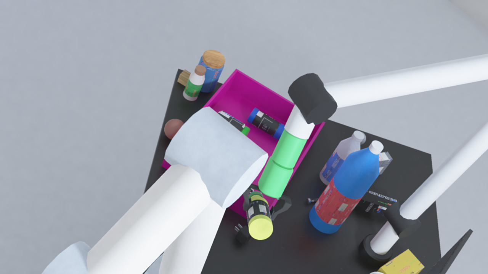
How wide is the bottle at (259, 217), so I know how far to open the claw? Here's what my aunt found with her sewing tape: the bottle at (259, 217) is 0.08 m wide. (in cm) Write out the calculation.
Real size ≈ 8.0 cm (from the question)
So the width is 8.0 cm.
